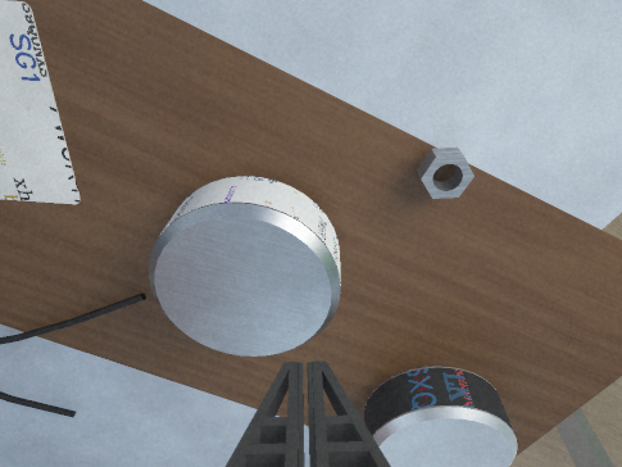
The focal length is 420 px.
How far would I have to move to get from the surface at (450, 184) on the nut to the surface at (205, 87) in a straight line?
Roughly 11.2 cm

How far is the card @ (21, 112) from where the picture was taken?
Roughly 17.8 cm

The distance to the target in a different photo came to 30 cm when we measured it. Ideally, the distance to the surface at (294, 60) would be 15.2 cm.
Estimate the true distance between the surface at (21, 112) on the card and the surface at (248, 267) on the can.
Roughly 11.9 cm

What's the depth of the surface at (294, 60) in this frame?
Roughly 16.4 cm

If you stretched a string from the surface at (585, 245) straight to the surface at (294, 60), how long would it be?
Roughly 16.2 cm

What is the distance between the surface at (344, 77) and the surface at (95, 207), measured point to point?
Roughly 13.3 cm

